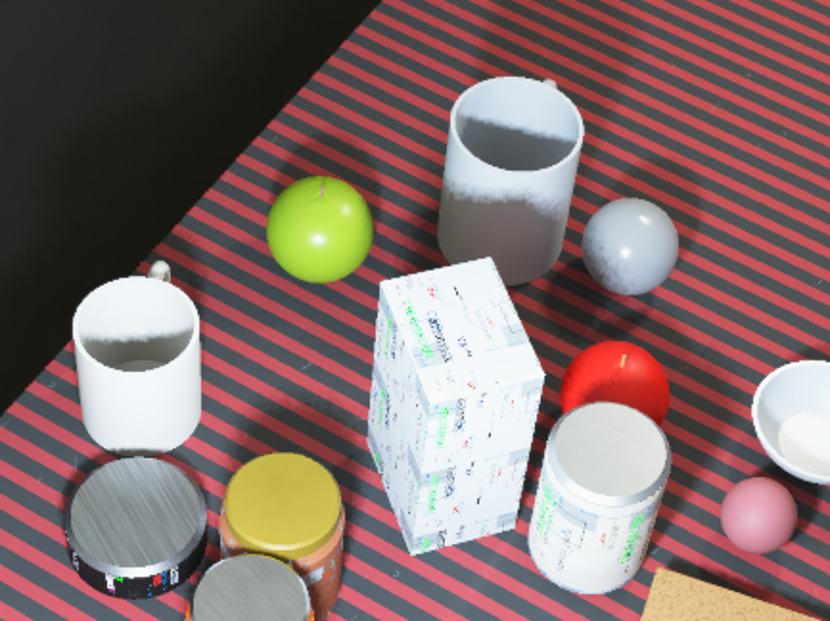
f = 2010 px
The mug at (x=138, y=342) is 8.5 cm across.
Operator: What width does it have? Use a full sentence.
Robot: The mug at (x=138, y=342) has a width of 8.5 cm.
